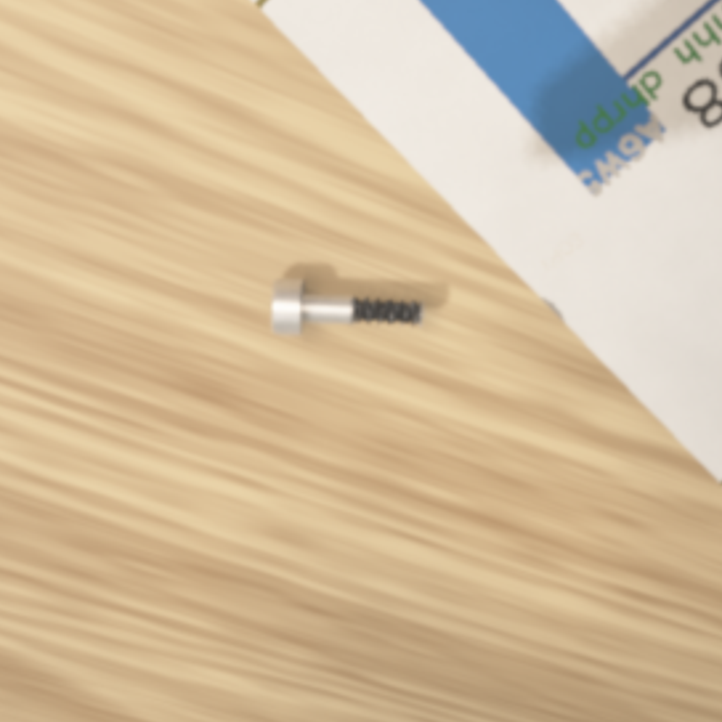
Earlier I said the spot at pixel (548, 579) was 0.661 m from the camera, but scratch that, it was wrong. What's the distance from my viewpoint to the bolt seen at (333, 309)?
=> 0.221 m
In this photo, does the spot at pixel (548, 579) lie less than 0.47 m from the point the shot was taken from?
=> Yes
